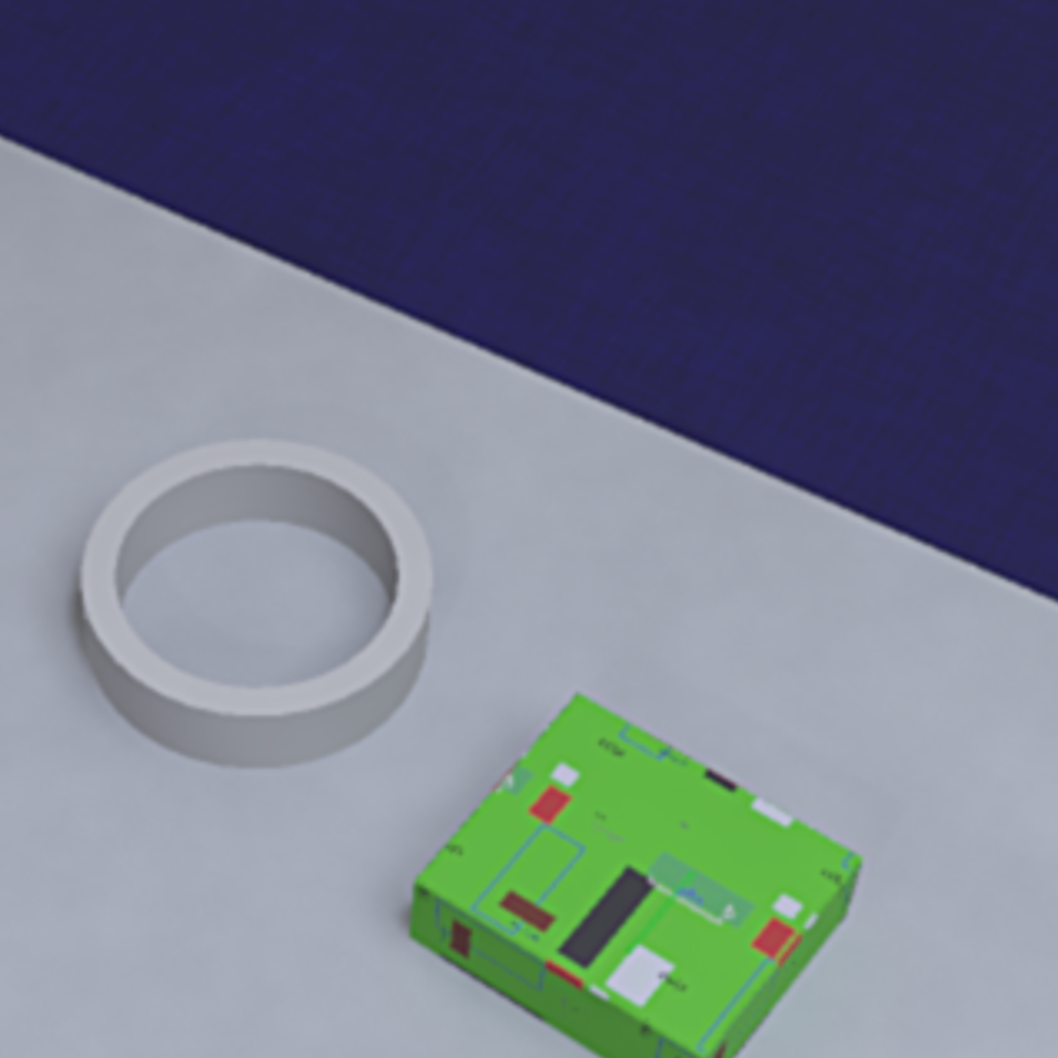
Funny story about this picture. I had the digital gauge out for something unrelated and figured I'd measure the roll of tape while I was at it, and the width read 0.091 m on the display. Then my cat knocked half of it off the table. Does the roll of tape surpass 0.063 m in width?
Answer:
yep
